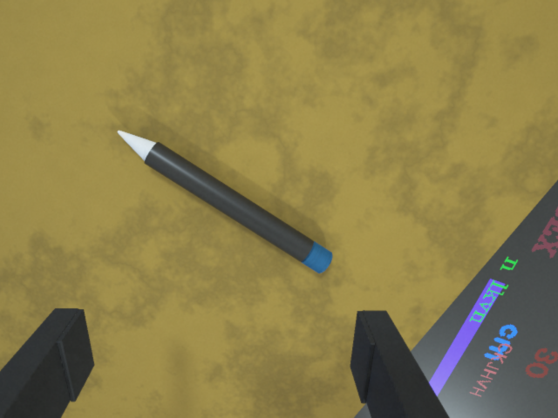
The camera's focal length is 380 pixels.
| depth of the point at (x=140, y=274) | 9 inches |
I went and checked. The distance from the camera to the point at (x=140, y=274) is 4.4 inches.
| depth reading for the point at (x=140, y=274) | 4.4 inches |
